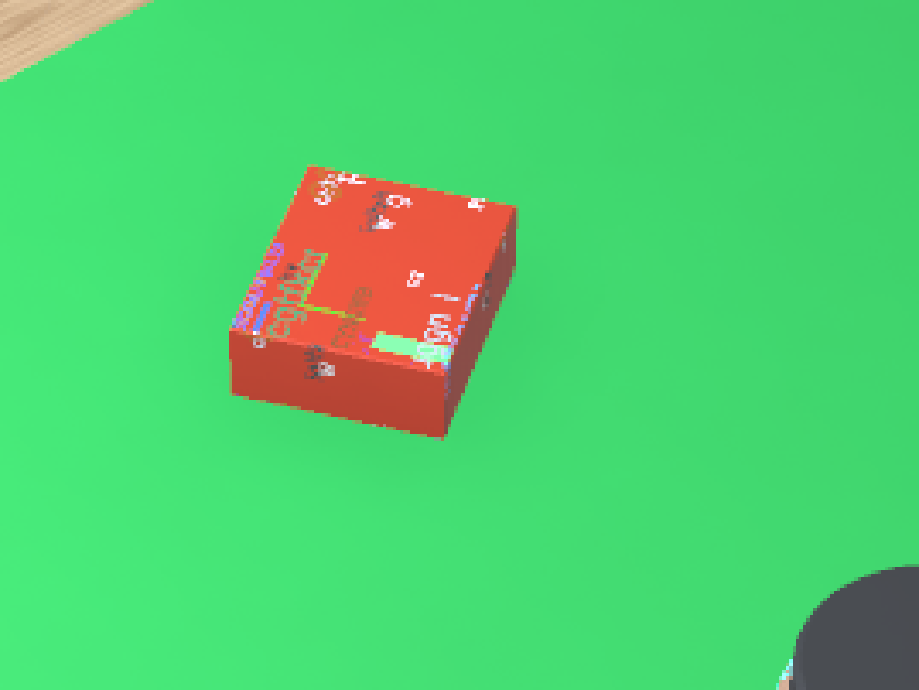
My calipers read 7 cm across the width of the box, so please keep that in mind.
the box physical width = 7 cm
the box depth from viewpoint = 120 cm
